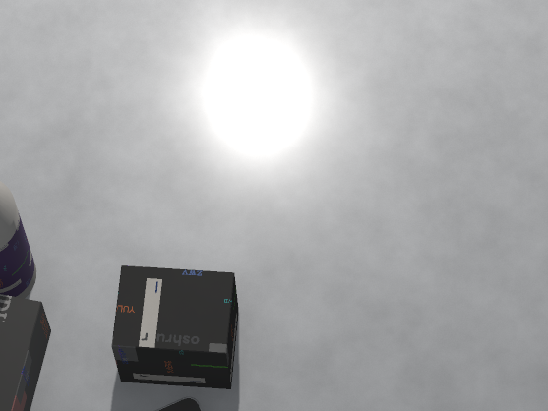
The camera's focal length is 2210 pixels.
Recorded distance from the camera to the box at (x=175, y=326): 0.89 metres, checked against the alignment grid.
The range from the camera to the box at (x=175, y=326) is 0.89 metres.
